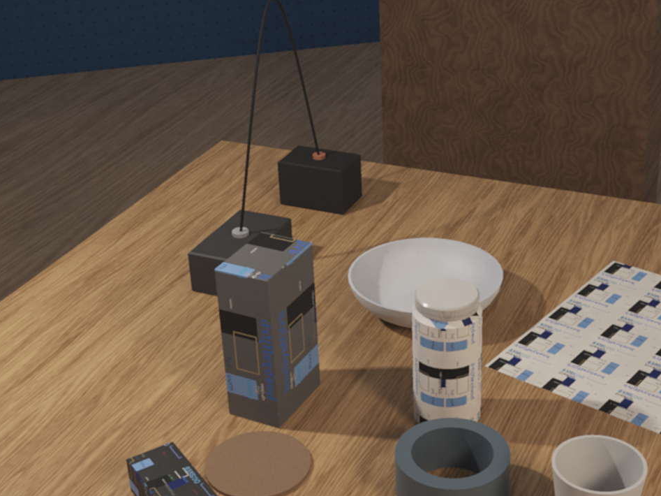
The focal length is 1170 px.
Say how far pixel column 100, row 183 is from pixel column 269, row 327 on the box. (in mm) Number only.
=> 2247
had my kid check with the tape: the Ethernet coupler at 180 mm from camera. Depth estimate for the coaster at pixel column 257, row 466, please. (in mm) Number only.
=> 1146
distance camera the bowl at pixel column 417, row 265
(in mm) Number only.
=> 1459
